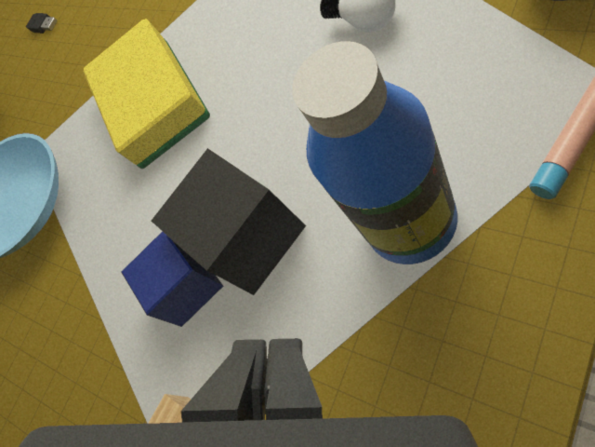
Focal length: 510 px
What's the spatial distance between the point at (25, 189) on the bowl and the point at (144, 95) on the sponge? 14 centimetres
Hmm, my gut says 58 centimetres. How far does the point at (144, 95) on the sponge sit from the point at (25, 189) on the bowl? 14 centimetres
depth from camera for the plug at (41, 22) 49 centimetres
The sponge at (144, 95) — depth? 36 centimetres
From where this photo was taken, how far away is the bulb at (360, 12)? 31 centimetres
